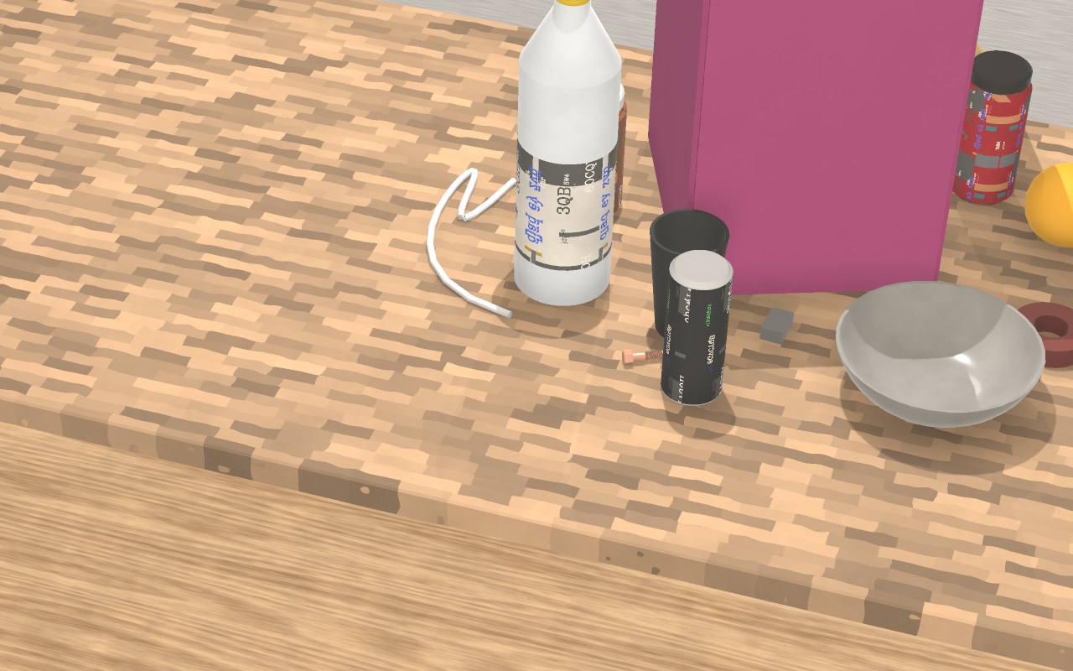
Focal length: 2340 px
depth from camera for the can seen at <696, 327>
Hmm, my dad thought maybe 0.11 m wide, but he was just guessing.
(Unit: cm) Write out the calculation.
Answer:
True size ~ 5.2 cm
Opposite edges: (665, 325), (726, 330)
Apparent size = sqrt((726 - 665)**2 + (330 - 325)**2) = 61 px
Distance = focal length * true size / apparent size = 2340 * 5.2 / 61 = 199.5 cm
